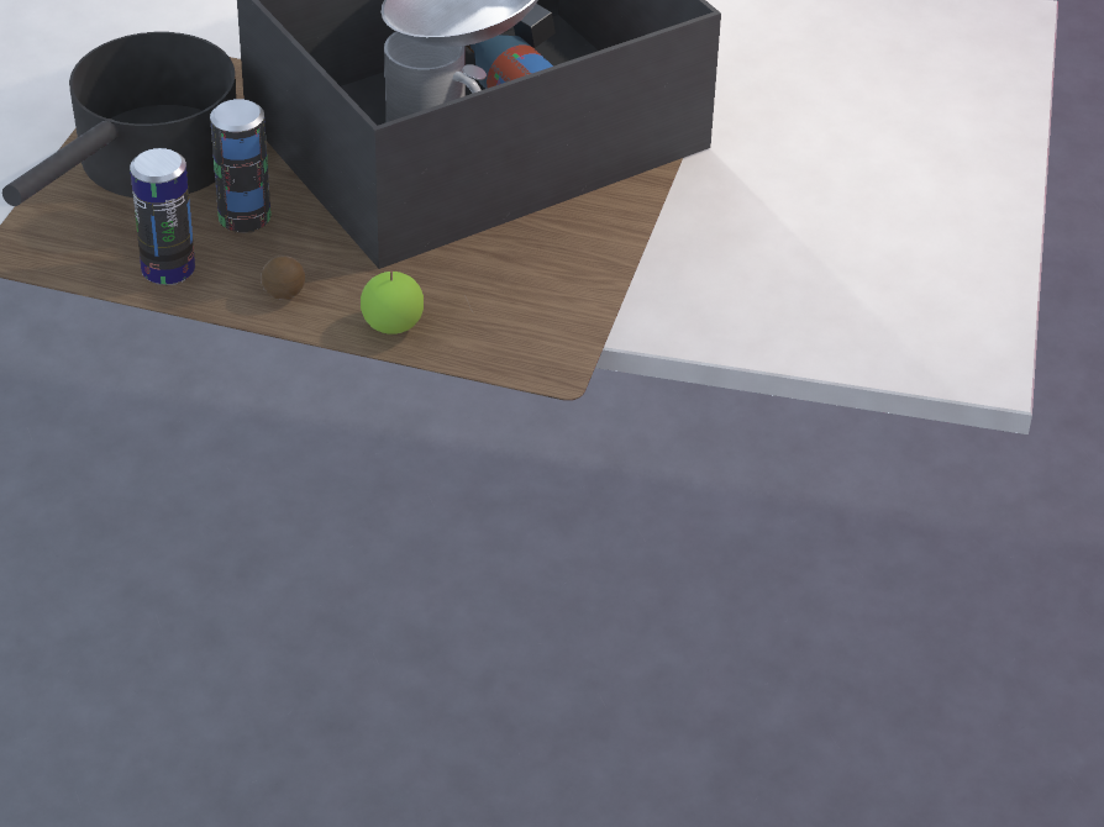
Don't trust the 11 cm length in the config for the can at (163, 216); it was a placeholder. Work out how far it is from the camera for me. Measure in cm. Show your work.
True span ≈ 14.0 cm
Edge pixels: (156, 148), (169, 284)
Span in the image = √((169 - 156)² + (284 - 148)²) = 137 px
Focal length ≈ 2350 px
Depth = focal length × true span / span in the image = 2350 × 14.0 / 137 = 240.1 cm
